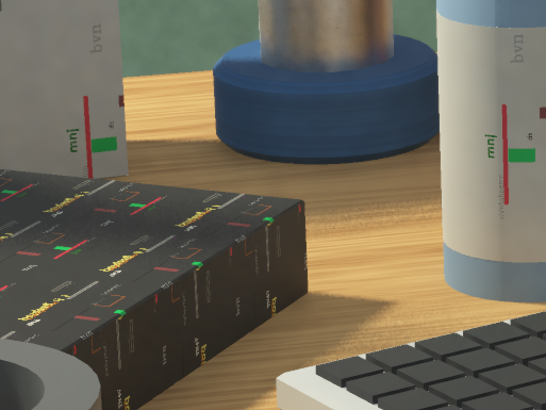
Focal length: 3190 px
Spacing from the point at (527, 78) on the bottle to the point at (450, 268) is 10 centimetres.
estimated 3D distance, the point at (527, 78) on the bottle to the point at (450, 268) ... 10 centimetres
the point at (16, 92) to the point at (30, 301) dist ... 31 centimetres
